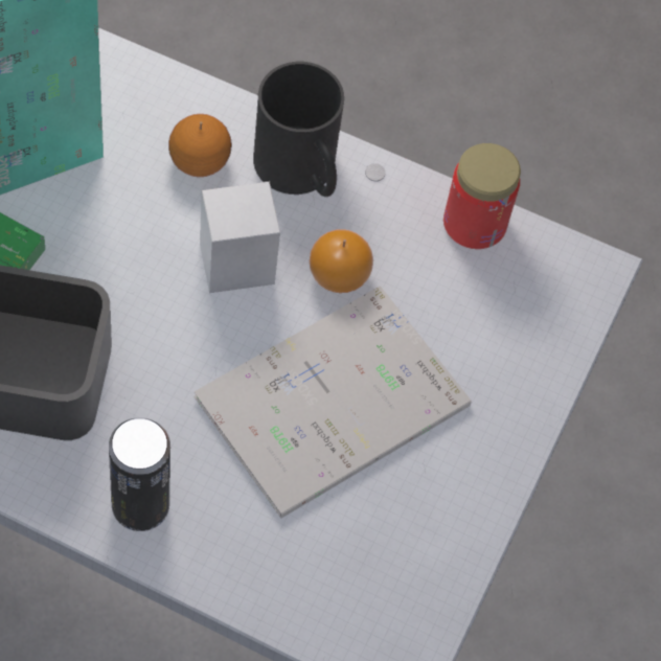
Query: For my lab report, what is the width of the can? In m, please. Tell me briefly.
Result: 0.05 m or so.
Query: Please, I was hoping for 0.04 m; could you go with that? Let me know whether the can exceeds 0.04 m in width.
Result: Yes
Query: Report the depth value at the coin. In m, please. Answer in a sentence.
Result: The coin sits about 1.96 m away.
